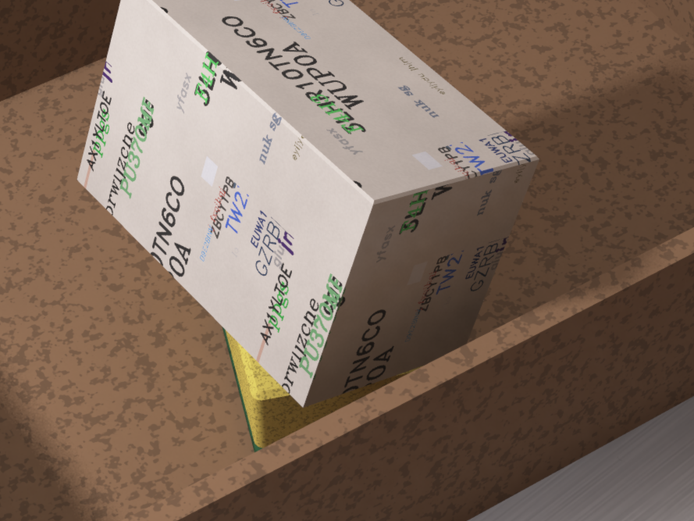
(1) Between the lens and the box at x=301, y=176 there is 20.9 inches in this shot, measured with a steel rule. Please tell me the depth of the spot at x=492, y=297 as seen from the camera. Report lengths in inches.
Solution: ~25.3 inches
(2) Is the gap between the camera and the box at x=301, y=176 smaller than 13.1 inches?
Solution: No
